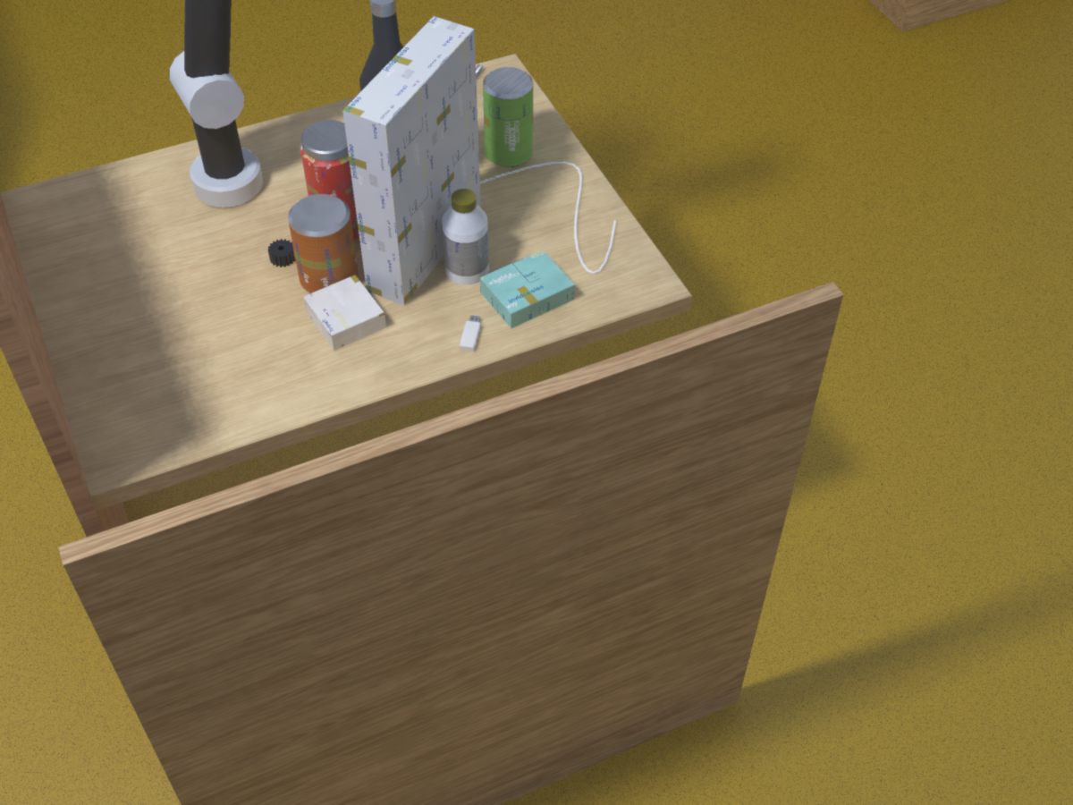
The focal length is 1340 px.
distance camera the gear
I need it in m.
1.69 m.

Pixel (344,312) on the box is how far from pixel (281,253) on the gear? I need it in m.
0.14 m.

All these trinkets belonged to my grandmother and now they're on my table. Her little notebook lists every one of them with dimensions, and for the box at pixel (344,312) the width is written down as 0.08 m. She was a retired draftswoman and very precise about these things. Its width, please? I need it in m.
0.08 m.

